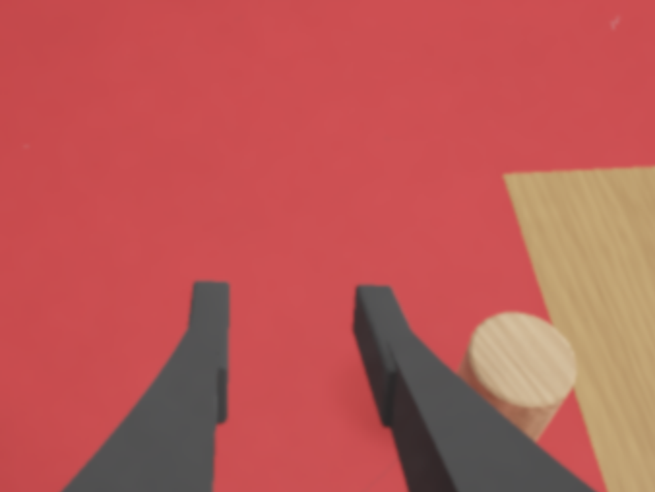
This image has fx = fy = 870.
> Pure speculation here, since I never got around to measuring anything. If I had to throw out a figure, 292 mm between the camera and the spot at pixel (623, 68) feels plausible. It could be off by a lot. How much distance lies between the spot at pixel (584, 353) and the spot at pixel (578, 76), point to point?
The Euclidean distance from the spot at pixel (584, 353) to the spot at pixel (578, 76) measures 142 mm.
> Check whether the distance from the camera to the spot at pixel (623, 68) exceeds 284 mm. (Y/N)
Y
